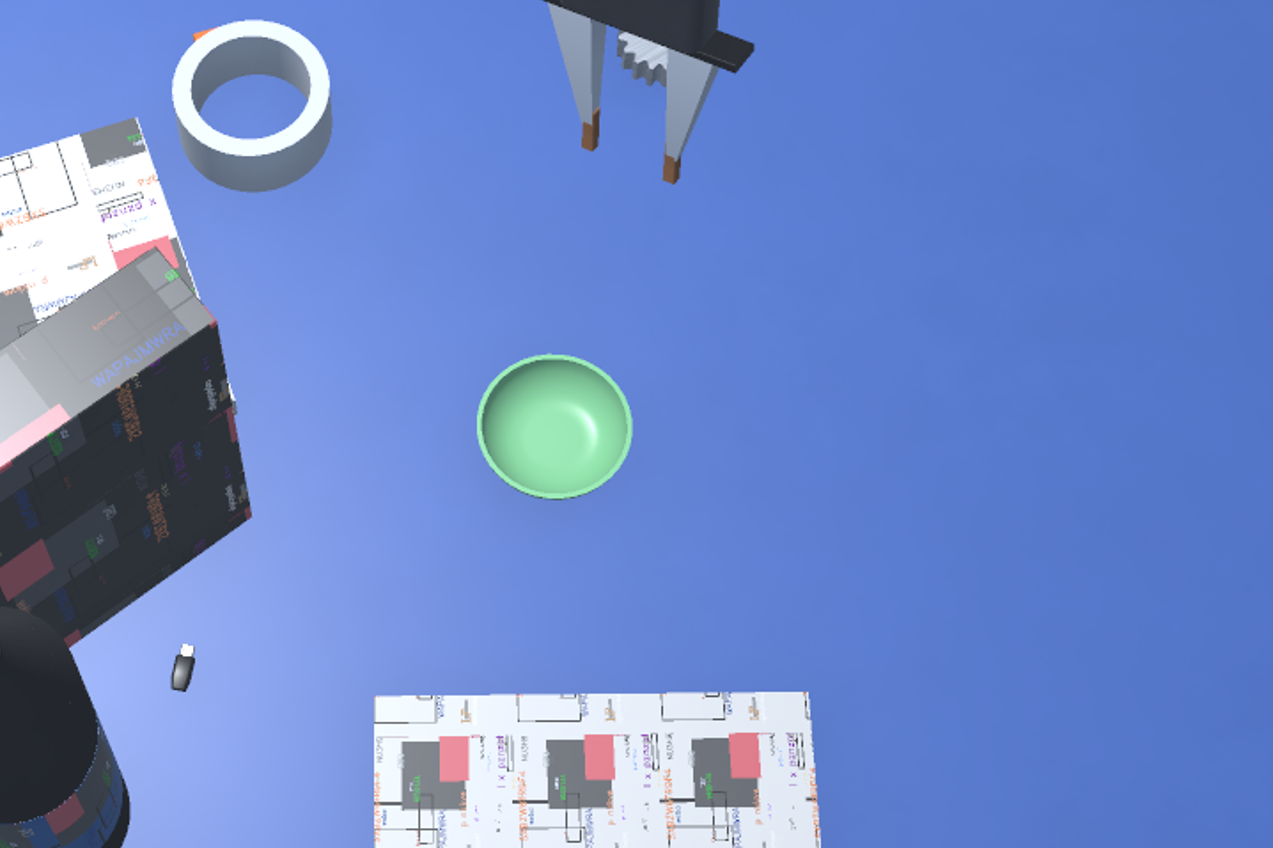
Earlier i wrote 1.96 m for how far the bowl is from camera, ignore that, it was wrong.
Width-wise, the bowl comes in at 0.09 m.
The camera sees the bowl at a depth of 1.52 m.
